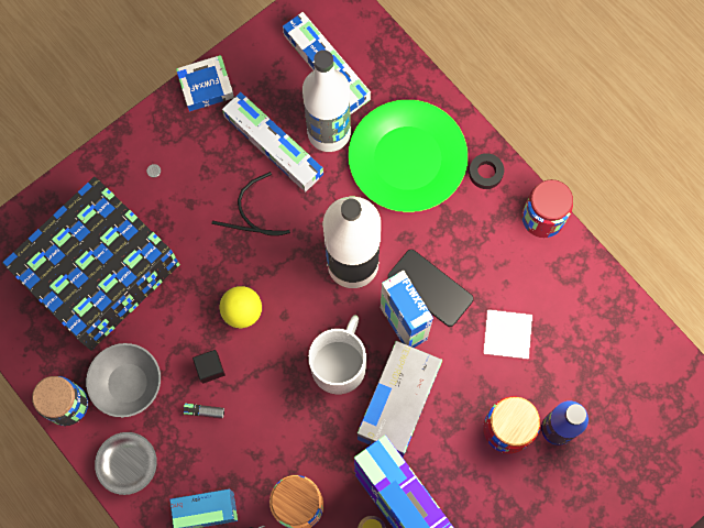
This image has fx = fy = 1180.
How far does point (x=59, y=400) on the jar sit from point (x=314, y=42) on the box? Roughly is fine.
About 0.8 metres, straight-line.
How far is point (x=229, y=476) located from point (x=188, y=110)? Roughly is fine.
Just about 0.6 metres.
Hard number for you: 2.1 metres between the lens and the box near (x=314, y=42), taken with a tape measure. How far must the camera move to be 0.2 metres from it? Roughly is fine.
Going by the figure you gave, it's 1.9 metres.
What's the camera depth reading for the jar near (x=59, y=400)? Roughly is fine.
The depth is 1.9 metres.
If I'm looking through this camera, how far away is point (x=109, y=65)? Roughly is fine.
The depth is 2.9 metres.
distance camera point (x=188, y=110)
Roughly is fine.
The camera is 2.1 metres from point (x=188, y=110).
